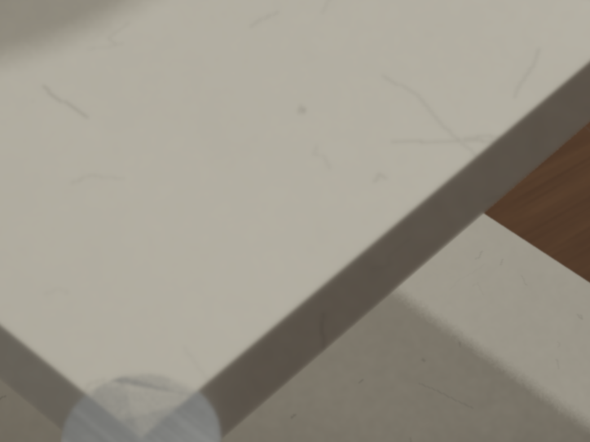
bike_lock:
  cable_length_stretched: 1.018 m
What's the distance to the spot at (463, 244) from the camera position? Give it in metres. 0.513 m
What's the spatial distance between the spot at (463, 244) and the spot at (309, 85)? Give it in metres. 0.26 m
